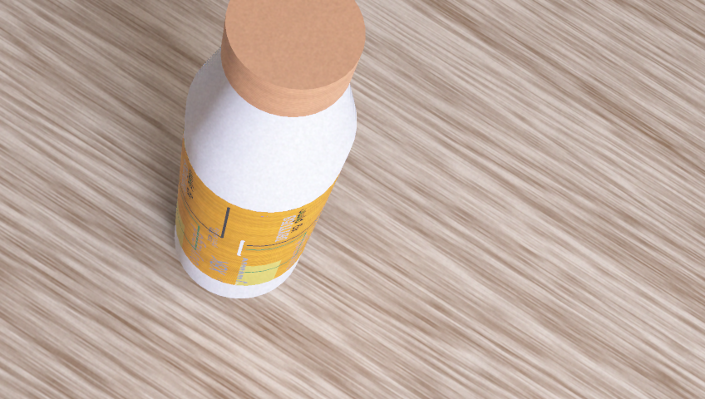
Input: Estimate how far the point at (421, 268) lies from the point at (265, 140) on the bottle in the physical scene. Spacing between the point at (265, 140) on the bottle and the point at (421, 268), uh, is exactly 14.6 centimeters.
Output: 14.6 centimeters.
